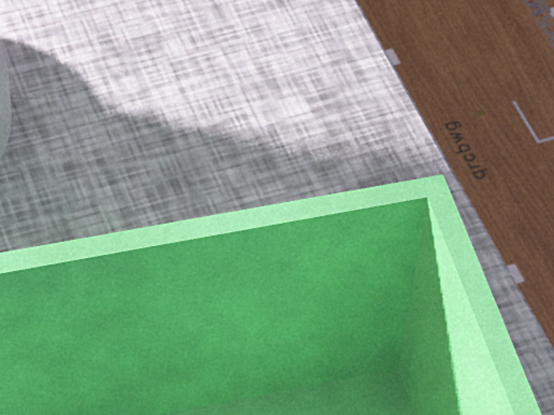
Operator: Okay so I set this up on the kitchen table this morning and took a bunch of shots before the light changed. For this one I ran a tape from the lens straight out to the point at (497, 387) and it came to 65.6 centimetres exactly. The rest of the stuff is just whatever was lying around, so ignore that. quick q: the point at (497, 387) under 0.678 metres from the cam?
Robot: Yes.
